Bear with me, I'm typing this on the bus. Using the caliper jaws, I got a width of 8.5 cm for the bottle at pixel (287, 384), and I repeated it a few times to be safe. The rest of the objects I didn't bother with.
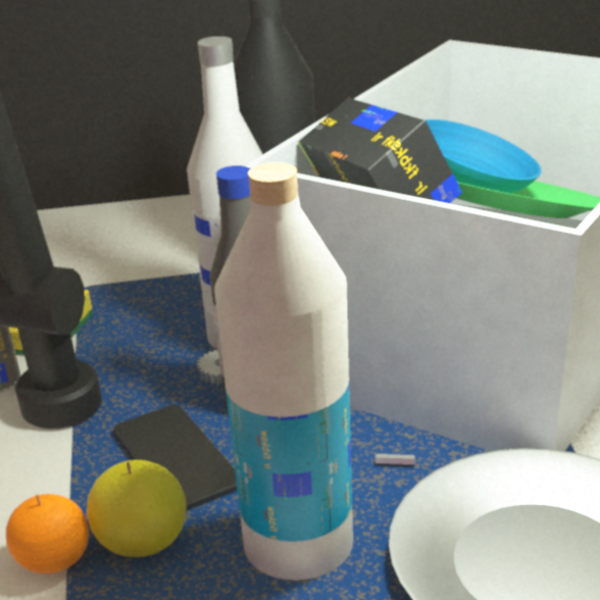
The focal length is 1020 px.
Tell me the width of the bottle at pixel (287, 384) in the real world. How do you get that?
Actual size: about 8.5 cm (as stated)
No estimate is needed, so the answer is 8.5 cm.
